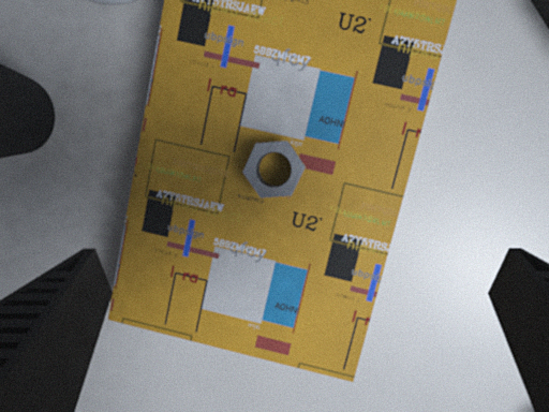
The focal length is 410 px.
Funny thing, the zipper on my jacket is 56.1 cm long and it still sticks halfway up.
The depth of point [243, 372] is 25.2 cm.
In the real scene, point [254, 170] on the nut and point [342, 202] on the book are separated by 4.8 cm, point to point.
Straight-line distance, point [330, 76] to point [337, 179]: 5 cm.
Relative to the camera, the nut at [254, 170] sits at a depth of 19.2 cm.
